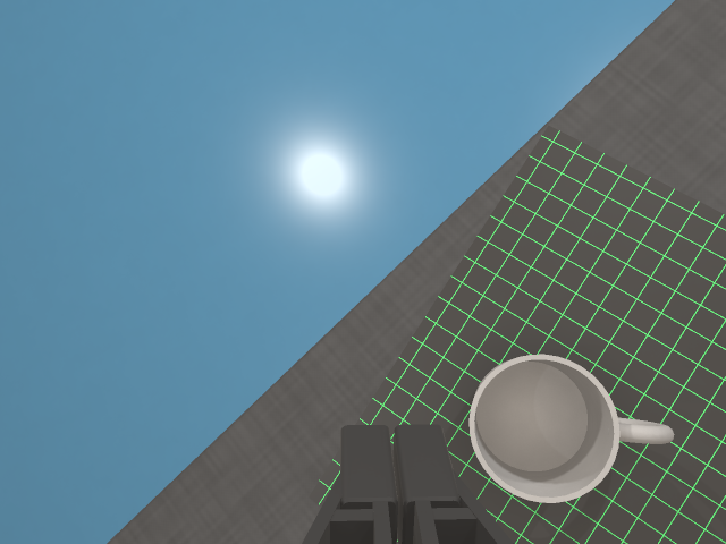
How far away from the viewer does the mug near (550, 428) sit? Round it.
15 inches
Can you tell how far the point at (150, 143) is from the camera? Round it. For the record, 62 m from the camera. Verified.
About 62 inches, going by the photo. Is 62 m a typo?
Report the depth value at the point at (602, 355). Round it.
16 inches
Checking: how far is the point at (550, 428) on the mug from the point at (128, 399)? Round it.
51 inches
